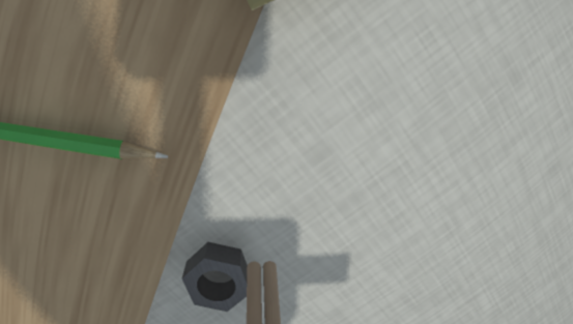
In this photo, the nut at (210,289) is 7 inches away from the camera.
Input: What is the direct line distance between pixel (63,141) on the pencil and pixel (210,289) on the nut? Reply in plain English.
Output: I get 4 inches.
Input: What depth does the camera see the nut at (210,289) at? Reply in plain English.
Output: 7 inches, as you mentioned.
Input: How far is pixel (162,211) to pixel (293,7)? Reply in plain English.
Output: It comes to 4 inches.
